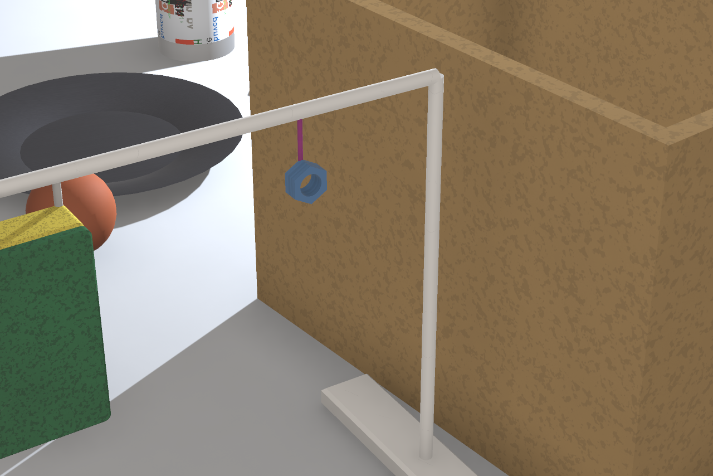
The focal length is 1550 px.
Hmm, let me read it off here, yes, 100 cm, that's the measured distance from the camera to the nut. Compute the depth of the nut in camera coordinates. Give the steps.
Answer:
Distance ≈ 100.0 cm (from the question)
Answer: 100.0 cm
